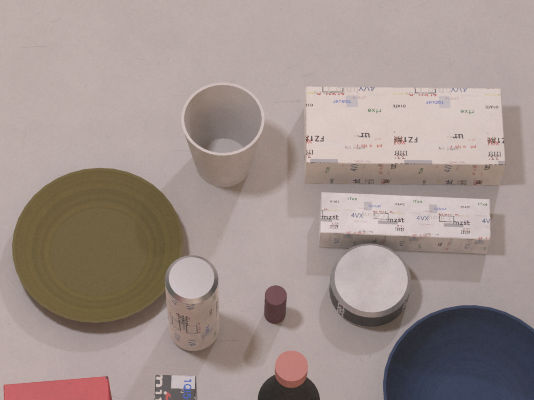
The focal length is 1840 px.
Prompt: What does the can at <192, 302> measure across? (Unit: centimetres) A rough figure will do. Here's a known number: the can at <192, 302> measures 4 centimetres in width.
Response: According to the information above, 4 centimetres.

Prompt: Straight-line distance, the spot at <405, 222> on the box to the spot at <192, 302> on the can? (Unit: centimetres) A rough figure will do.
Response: 21 centimetres

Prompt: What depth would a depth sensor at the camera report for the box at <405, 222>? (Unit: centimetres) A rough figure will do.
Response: That's 151 centimetres.

